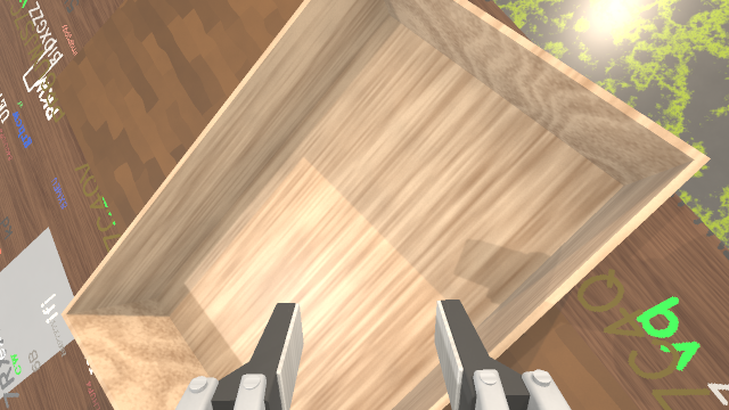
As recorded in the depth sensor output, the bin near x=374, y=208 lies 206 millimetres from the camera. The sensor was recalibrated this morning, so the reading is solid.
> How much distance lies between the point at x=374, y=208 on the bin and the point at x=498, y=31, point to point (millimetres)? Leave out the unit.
110
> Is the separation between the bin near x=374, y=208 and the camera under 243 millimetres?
yes
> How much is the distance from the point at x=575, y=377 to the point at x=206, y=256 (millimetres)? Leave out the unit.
229
